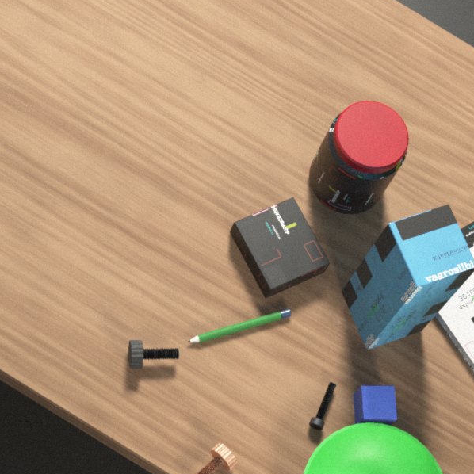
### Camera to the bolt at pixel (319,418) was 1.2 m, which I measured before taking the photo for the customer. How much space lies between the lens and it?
1.2 m

